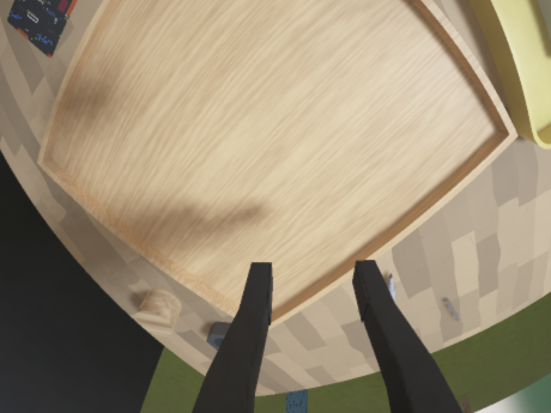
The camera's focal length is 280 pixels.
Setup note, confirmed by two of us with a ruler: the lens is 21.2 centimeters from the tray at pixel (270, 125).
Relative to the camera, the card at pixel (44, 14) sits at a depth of 16.6 centimeters.
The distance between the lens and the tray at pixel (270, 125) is 21.2 centimeters.
